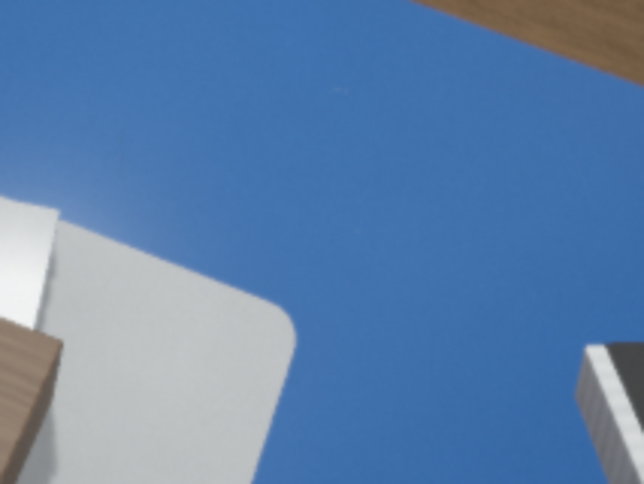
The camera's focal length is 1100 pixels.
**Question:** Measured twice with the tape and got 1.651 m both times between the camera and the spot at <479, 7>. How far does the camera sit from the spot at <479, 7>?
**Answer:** 1.651 m

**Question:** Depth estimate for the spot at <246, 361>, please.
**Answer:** 0.45 m

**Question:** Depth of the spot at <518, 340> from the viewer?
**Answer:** 0.487 m

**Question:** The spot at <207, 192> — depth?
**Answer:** 0.473 m

